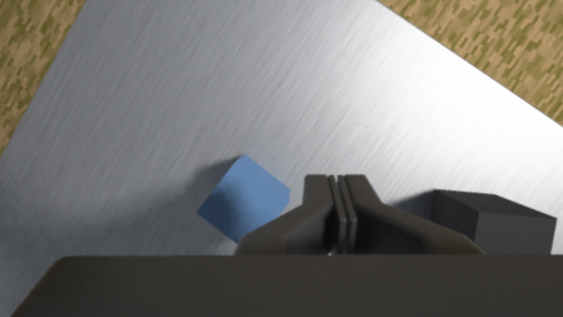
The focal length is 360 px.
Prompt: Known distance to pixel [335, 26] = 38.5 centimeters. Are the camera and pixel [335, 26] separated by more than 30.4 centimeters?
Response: Yep

